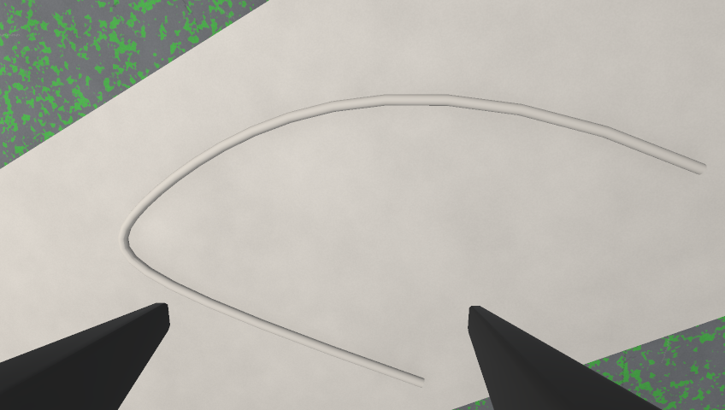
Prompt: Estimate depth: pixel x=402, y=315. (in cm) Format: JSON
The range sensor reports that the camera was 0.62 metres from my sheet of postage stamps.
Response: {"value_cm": 23.3}

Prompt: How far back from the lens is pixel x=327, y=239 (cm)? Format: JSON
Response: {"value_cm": 22.8}

